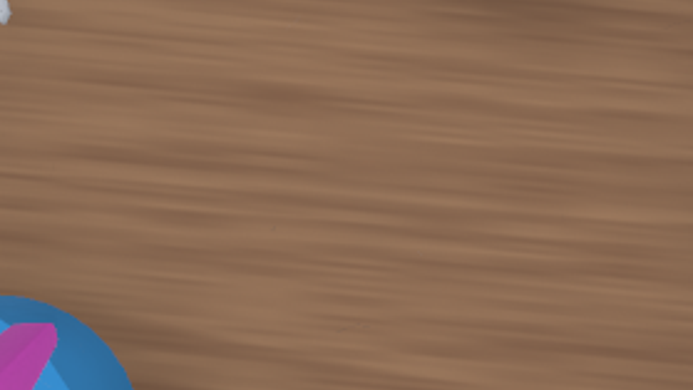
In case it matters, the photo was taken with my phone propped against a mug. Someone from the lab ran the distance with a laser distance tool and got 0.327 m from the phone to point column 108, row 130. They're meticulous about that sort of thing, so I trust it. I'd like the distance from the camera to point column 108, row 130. 0.327 m.
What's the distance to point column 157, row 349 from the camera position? 0.316 m.
